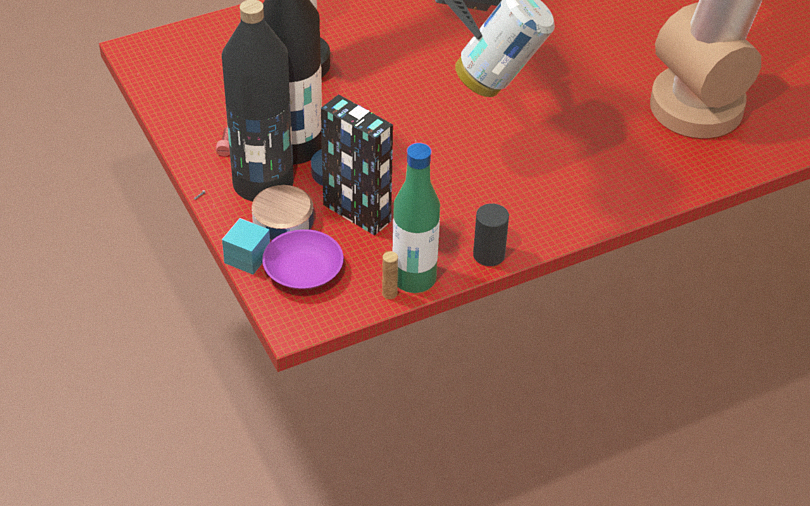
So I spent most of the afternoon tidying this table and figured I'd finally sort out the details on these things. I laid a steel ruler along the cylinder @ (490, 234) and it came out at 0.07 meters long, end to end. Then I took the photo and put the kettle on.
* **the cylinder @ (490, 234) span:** 0.07 meters
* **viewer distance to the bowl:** 1.6 meters
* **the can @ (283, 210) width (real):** 0.07 meters
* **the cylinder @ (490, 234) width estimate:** 0.03 meters
